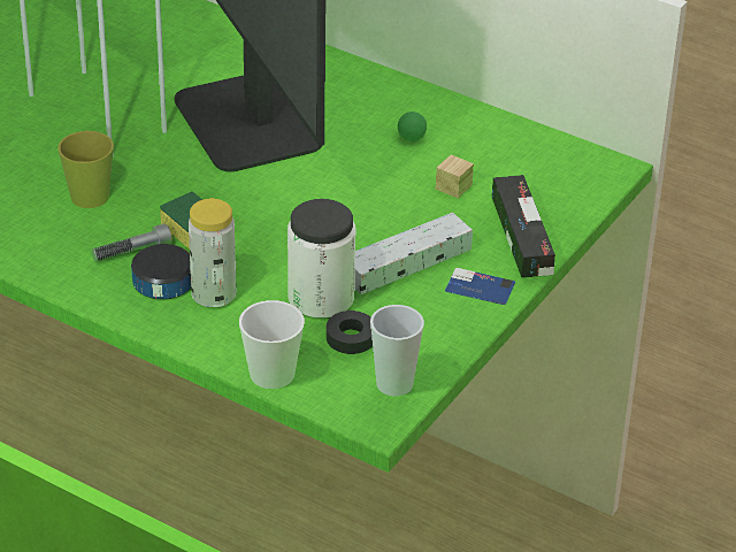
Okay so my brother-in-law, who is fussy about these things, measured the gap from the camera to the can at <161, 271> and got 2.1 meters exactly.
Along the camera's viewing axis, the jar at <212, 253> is 2 meters out.
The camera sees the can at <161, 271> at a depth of 2.1 meters.
